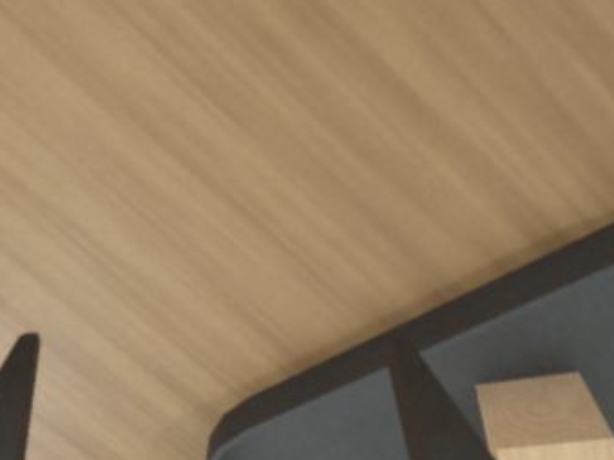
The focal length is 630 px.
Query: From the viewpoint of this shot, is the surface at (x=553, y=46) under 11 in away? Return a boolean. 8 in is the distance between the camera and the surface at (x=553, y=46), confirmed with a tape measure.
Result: true
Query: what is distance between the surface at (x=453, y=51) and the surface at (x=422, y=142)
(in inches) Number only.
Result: 1
